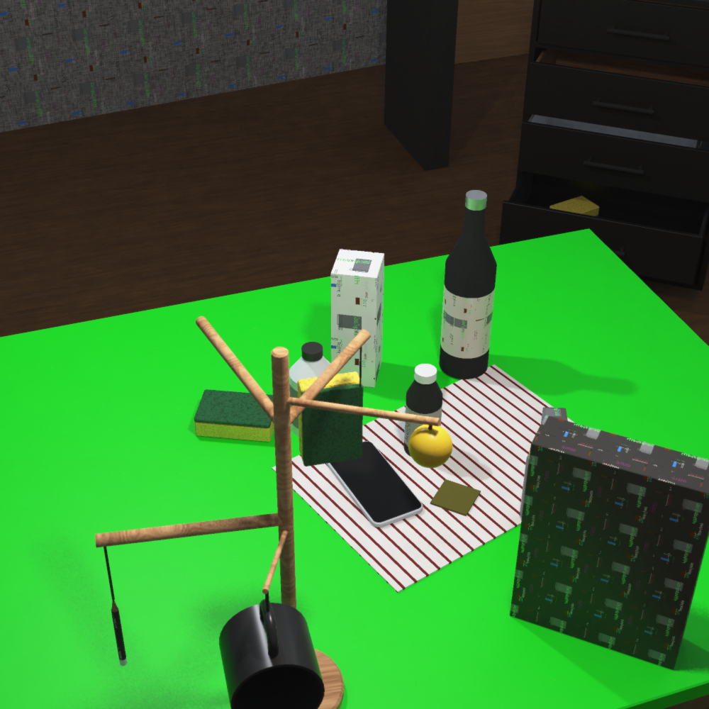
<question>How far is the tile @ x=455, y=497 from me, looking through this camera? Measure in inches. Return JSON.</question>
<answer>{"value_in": 64.2}</answer>
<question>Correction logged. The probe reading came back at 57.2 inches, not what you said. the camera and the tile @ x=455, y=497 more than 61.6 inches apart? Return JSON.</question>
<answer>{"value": false}</answer>
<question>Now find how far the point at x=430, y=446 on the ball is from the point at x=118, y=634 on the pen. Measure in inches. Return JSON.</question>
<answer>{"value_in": 14.8}</answer>
